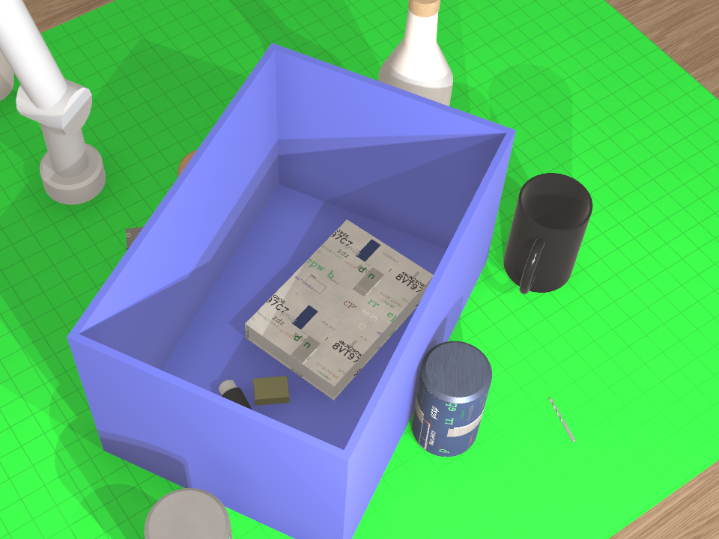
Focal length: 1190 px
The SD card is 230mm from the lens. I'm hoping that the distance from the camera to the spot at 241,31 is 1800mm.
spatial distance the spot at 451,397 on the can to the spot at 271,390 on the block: 207mm
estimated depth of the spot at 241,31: 1505mm
